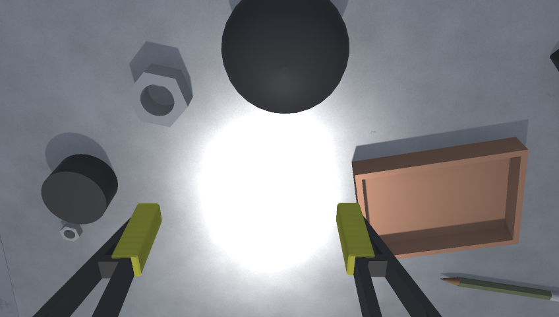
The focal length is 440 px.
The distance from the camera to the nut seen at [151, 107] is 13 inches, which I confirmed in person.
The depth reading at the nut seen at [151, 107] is 13 inches.
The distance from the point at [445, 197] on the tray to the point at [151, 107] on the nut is 10 inches.
